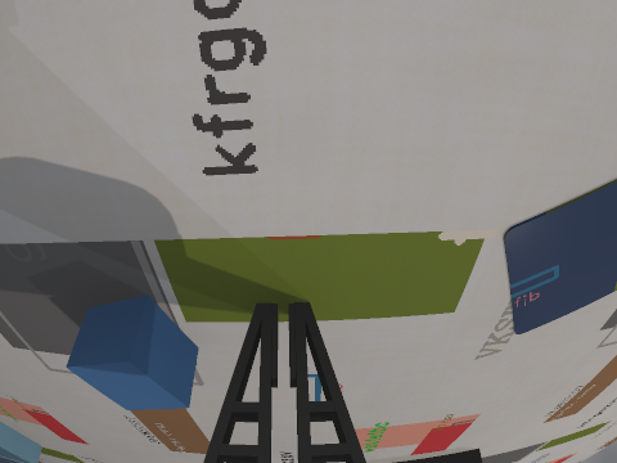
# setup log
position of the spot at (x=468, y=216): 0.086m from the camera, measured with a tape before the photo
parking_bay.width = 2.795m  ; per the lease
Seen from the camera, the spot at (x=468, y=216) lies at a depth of 0.086m.
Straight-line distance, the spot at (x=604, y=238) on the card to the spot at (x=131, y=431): 0.242m.
